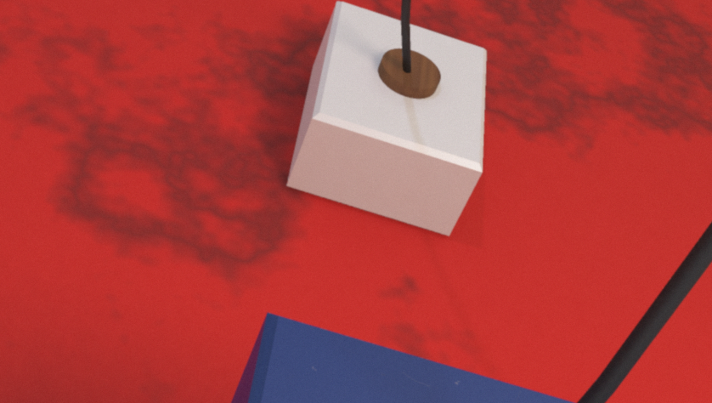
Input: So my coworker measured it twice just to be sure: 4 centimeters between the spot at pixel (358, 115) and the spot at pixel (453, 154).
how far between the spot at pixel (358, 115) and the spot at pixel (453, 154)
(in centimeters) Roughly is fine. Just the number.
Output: 4
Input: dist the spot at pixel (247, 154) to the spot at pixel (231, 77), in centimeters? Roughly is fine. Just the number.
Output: 5
